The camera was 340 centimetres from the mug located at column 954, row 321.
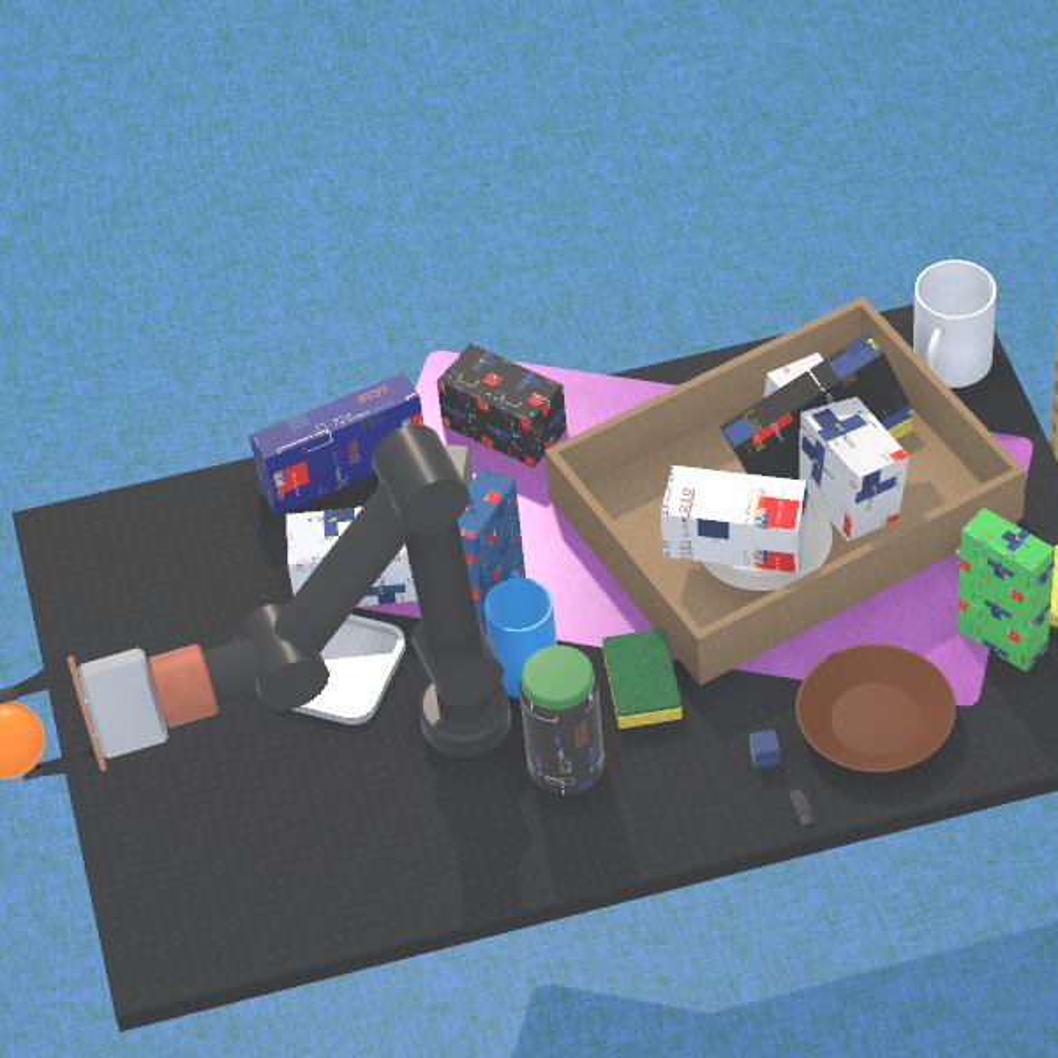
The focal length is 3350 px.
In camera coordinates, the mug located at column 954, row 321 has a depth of 340 centimetres.
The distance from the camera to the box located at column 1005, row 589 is 317 centimetres.
